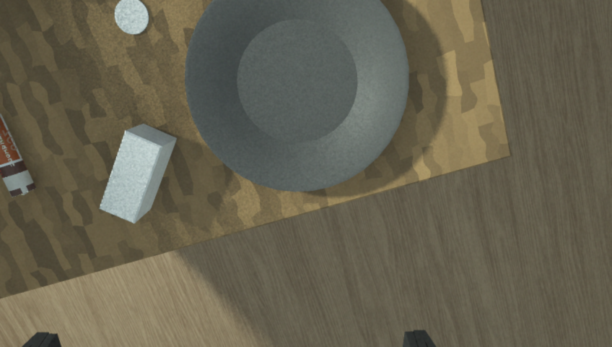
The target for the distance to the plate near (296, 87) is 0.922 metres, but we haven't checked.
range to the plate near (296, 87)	0.329 metres
